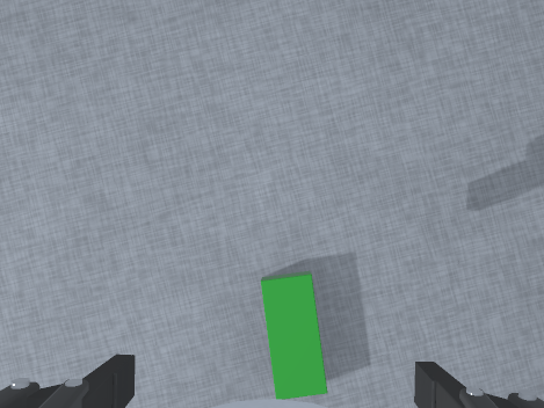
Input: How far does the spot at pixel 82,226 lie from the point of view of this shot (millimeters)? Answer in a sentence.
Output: Measured from the camera, the spot at pixel 82,226 is 279 mm away.
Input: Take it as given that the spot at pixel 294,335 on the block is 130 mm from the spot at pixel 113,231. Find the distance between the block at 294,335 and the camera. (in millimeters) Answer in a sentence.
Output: The block at 294,335 sits 261 mm from the camera.
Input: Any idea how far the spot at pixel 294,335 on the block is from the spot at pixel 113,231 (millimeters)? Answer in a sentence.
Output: The vector from the spot at pixel 294,335 on the block to the spot at pixel 113,231 has a length of 130 mm.
